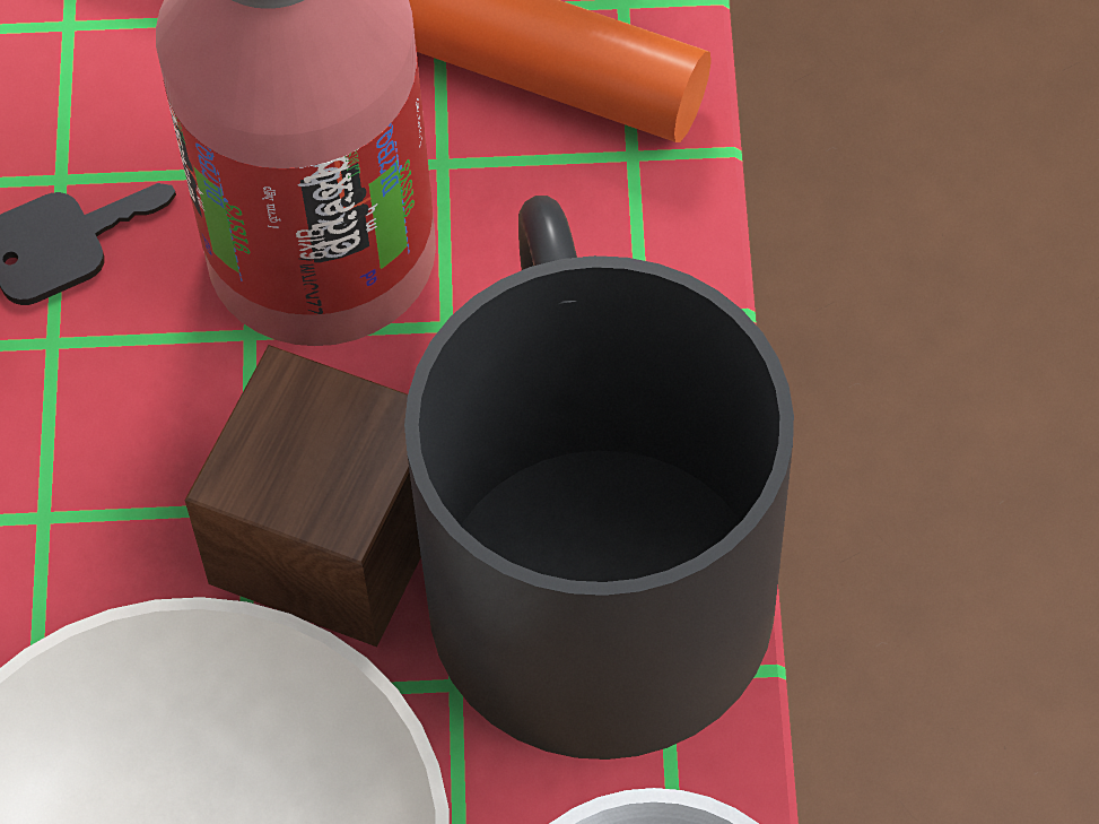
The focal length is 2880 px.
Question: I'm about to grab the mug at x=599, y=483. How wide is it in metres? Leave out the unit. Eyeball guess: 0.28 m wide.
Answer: 0.08

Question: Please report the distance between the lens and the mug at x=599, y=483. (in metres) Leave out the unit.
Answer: 0.698

